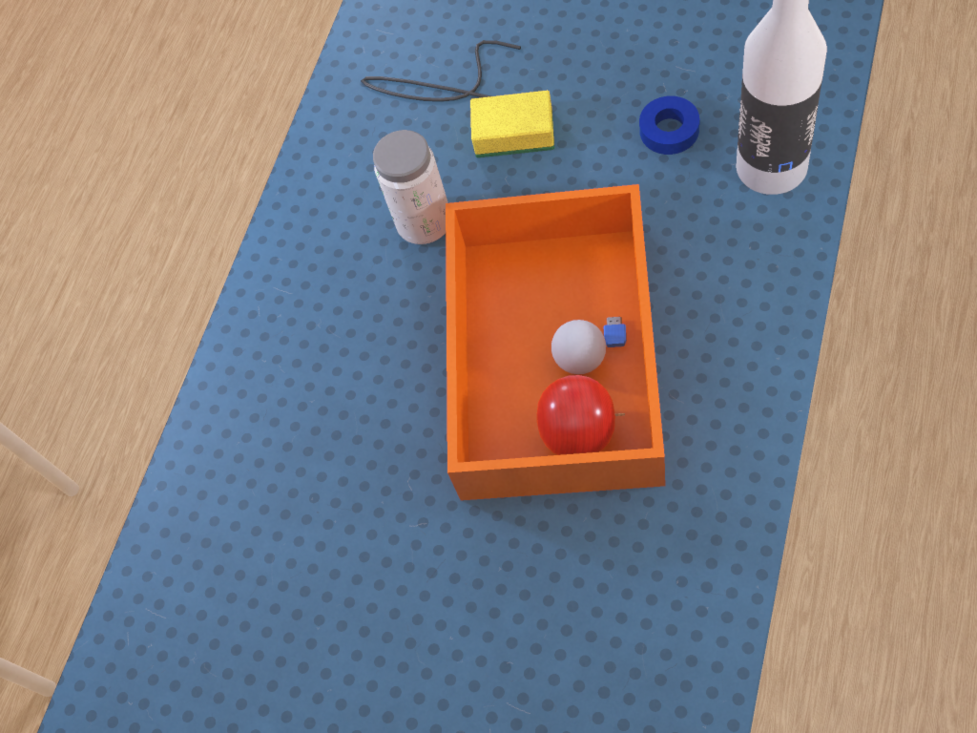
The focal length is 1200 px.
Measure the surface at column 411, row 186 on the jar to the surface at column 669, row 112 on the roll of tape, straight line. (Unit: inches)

I'd say 12.6 inches.

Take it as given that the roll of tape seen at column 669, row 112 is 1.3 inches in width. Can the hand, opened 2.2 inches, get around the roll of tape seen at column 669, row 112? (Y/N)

Y.

